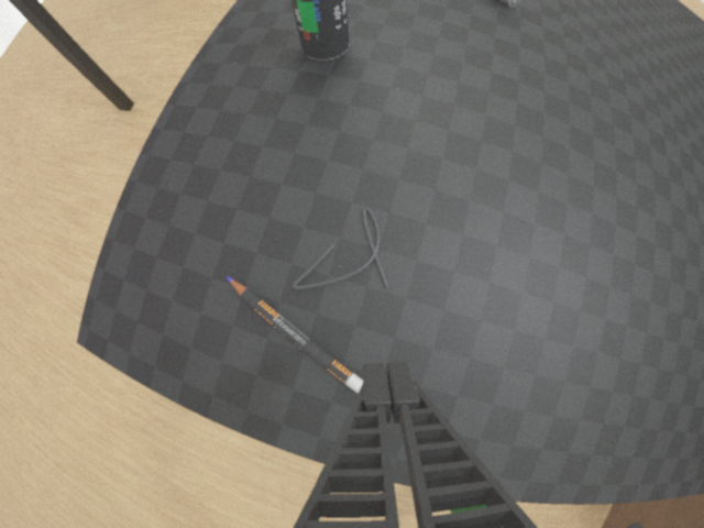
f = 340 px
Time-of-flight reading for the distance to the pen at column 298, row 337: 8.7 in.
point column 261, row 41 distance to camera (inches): 11.1
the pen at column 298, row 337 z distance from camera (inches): 8.7
